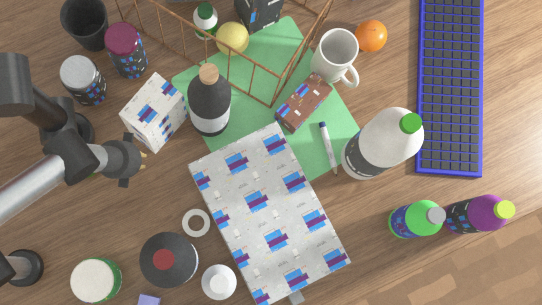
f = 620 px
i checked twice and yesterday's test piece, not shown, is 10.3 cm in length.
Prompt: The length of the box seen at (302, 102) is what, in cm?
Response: Estimated 11.8 cm.

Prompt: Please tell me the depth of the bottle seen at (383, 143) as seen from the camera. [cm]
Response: 97.9 cm from the camera.

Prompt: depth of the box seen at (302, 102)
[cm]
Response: About 119.2 cm.

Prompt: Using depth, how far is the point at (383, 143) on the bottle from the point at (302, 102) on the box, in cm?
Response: Estimated: 25.1 cm.

